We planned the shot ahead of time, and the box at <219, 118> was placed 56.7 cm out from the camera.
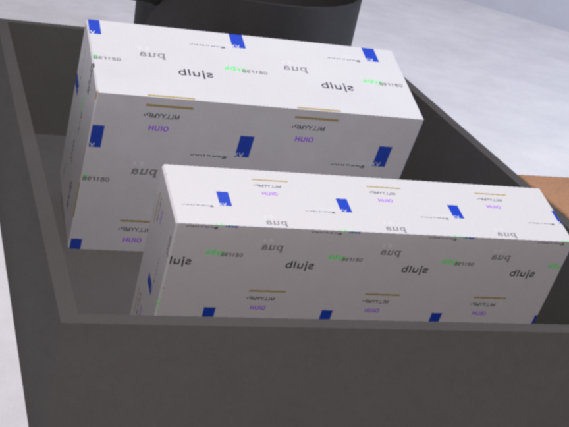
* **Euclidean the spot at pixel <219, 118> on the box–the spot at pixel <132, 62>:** 5 cm
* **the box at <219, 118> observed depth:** 56.7 cm
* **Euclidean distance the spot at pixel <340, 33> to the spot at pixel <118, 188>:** 31.3 cm
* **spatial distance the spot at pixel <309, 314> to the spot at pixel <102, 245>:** 16.3 cm
